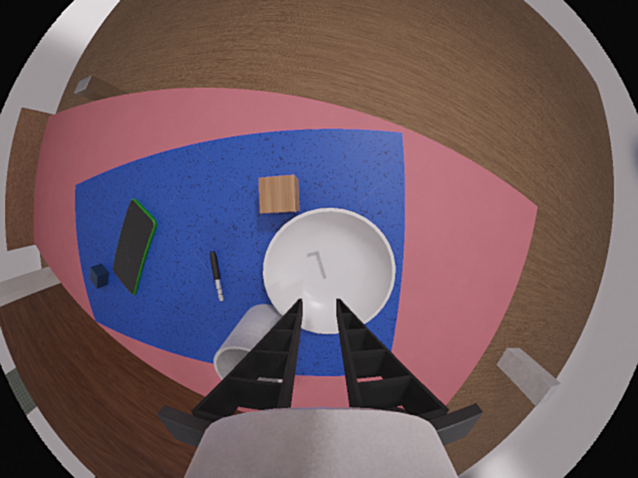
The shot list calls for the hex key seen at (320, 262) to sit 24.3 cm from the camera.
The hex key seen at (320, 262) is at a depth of 23.3 cm.
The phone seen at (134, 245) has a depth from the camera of 23.9 cm.
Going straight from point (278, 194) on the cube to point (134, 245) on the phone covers 25.3 cm.
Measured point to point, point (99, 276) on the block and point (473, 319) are 63.2 cm apart.
